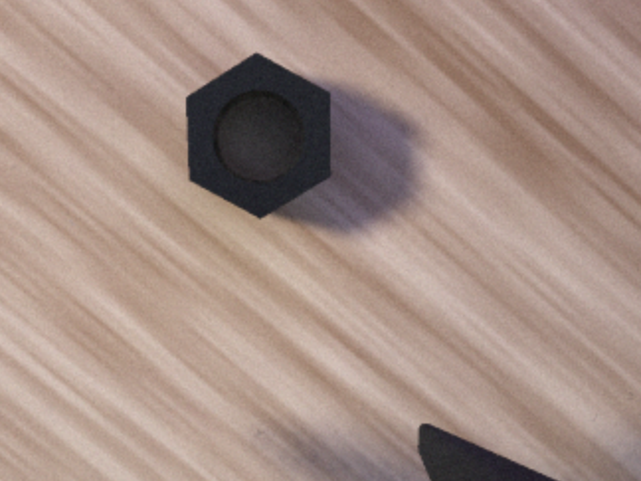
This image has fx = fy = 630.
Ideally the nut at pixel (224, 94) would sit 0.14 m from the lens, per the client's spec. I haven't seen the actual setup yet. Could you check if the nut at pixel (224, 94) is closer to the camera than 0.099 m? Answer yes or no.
no
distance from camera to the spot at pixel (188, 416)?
0.166 m
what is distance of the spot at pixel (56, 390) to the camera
0.162 m
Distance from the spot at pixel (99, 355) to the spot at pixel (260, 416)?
0.045 m
